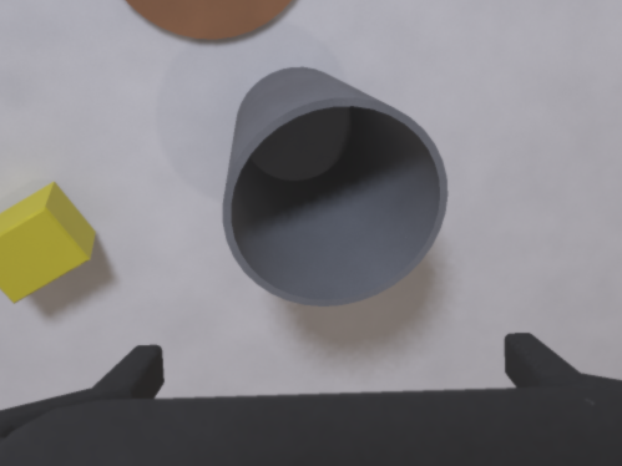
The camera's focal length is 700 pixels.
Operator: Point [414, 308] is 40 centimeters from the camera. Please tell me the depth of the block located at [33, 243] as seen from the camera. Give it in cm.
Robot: 30.8 centimeters
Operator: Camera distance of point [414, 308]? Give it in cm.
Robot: 40 centimeters
